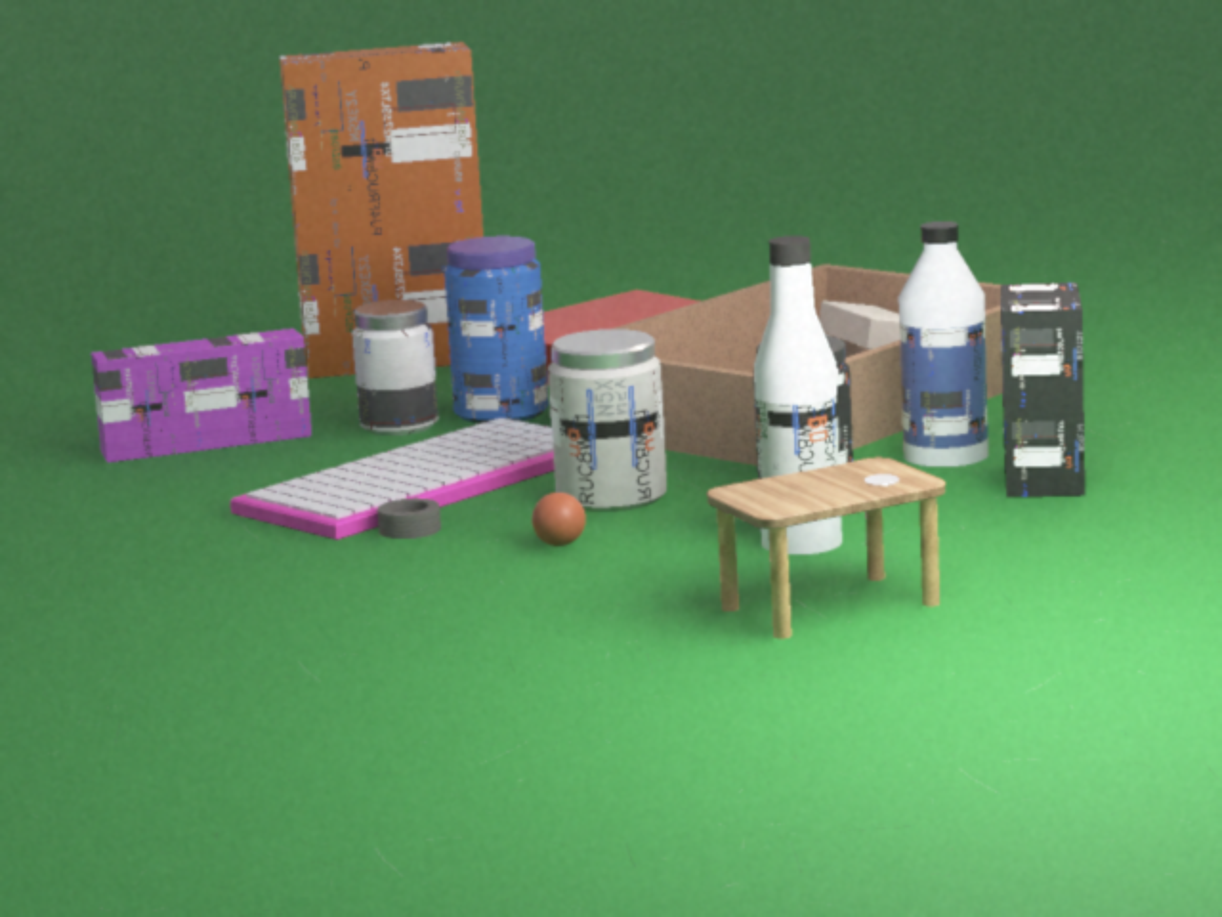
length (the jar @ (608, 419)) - 0.14 m
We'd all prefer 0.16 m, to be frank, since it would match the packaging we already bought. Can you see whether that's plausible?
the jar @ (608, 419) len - 0.14 m
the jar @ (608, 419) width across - 0.09 m
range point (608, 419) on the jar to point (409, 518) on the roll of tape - 0.17 m
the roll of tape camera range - 2.4 m
